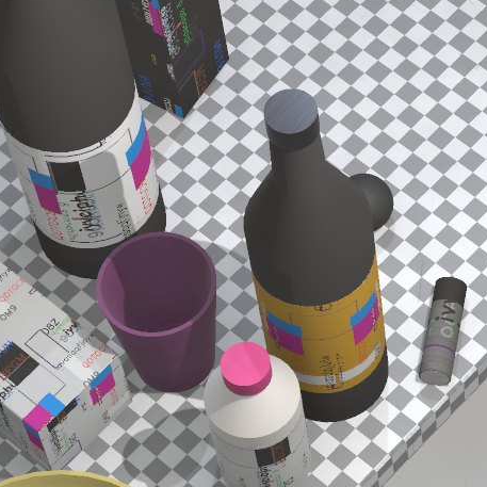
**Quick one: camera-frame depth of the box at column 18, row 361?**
It's roughly 1.65 metres from the lens.

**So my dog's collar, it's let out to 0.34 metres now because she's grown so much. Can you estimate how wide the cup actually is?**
About 0.07 metres.

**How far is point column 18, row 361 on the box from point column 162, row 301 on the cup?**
It's about 0.11 metres.

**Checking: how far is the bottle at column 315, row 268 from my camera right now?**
I'd estimate 1.52 metres.

